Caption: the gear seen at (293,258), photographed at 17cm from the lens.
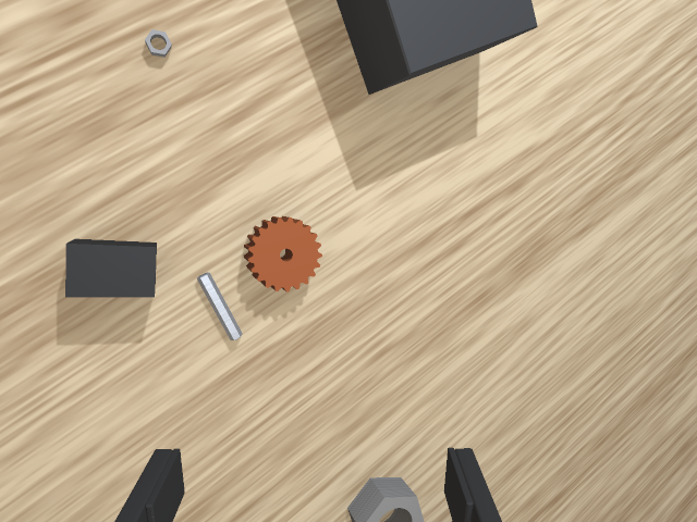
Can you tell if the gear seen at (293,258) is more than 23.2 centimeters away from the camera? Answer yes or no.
no

